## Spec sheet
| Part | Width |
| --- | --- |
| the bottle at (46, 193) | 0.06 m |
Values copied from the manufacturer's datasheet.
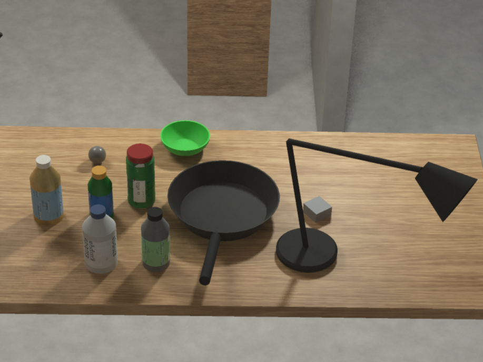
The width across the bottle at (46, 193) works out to 0.06 m.
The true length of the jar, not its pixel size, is 0.14 m.
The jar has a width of 0.06 m.
